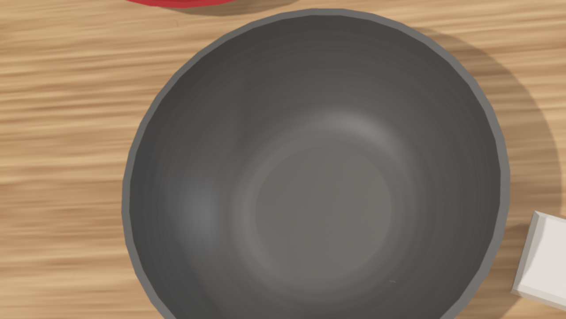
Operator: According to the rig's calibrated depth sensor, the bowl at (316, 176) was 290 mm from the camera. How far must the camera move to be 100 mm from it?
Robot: 190 mm
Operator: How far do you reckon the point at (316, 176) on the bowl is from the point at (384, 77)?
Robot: about 48 mm
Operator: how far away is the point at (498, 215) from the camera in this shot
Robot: about 231 mm
